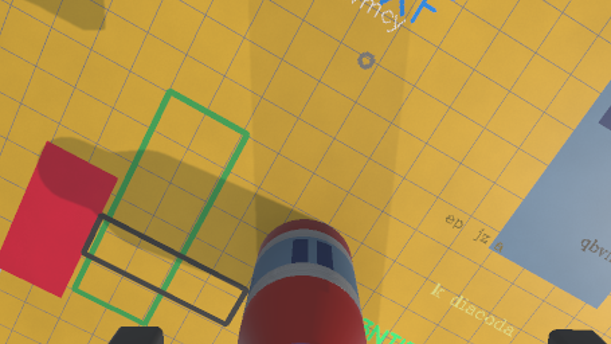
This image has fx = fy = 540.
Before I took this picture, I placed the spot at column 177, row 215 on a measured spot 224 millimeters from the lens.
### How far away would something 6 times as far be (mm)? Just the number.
1344

